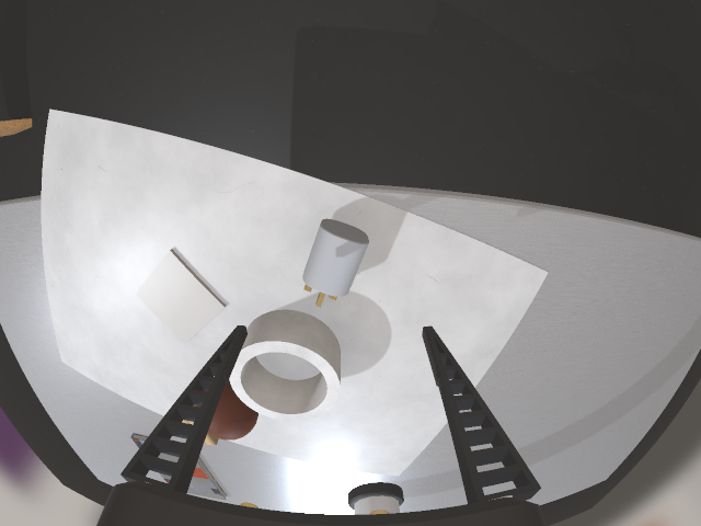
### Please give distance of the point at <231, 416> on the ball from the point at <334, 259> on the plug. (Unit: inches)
Close to 7.2 inches.

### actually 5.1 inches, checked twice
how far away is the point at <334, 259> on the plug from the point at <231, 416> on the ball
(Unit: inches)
Straight line: 5.1 inches.

